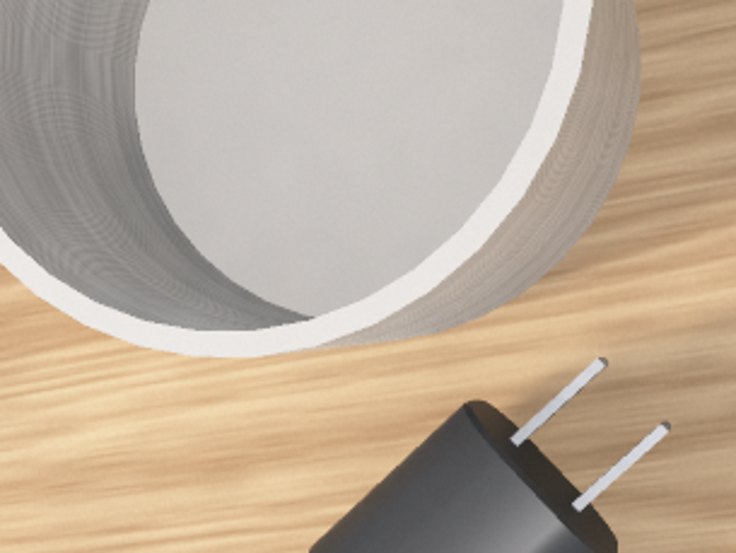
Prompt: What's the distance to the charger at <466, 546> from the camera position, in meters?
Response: Seen from the camera, the charger at <466, 546> lies at a depth of 0.242 m.

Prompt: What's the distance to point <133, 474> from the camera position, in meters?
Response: Seen from the camera, point <133, 474> lies at a depth of 0.282 m.

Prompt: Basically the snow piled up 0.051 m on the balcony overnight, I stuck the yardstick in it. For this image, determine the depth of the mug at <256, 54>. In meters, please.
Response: The camera is separated from the mug at <256, 54> by 0.274 m.

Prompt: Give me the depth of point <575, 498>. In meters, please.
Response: Relative to the camera, point <575, 498> sits at a depth of 0.257 m.

